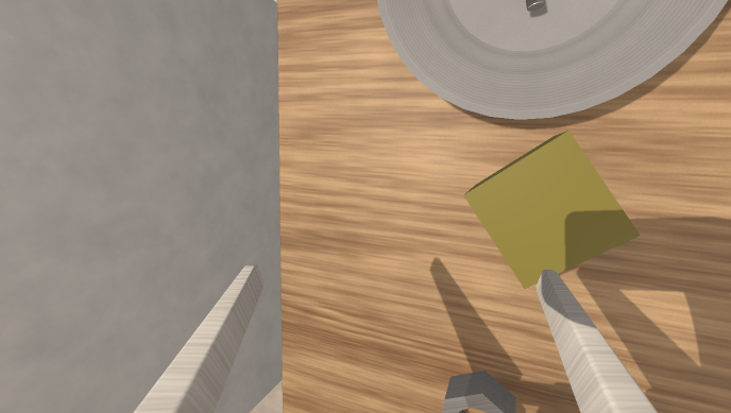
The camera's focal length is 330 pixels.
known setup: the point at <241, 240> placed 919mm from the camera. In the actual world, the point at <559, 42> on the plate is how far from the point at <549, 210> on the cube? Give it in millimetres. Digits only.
114

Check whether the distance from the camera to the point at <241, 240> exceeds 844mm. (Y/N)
Y

